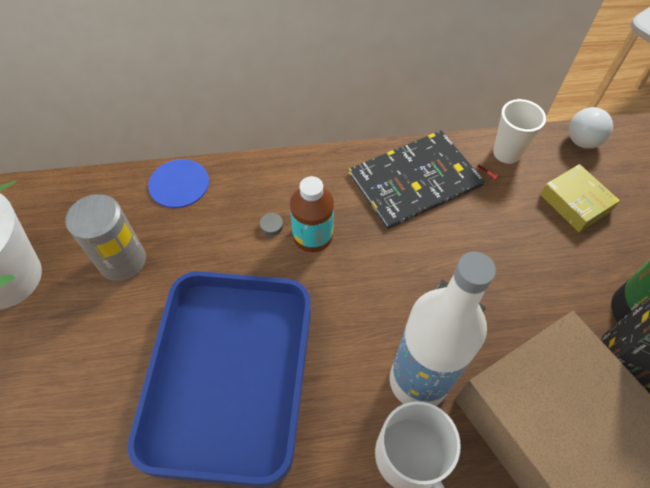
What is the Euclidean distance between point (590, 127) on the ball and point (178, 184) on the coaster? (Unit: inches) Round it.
Around 26 inches
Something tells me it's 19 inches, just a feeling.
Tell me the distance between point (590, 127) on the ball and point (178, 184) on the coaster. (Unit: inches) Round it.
Around 26 inches
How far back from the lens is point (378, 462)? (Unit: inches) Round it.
Around 24 inches
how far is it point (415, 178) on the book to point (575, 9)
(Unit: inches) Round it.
Around 25 inches
